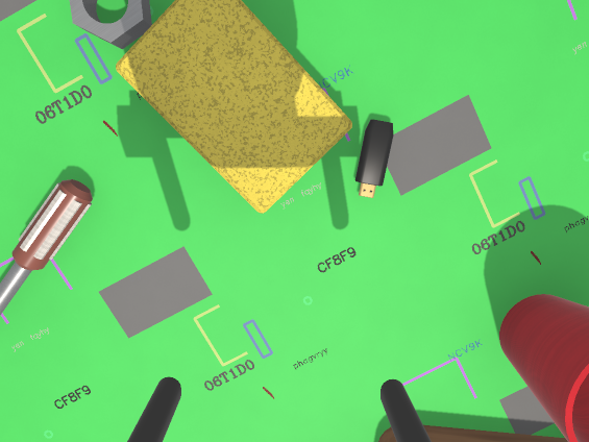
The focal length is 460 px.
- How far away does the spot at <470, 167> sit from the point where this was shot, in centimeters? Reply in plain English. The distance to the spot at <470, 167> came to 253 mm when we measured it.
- The camera is 25.3 centimetres from the spot at <470, 167>.
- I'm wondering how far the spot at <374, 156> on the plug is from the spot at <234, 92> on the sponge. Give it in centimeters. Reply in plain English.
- Straight line: 8 centimetres.
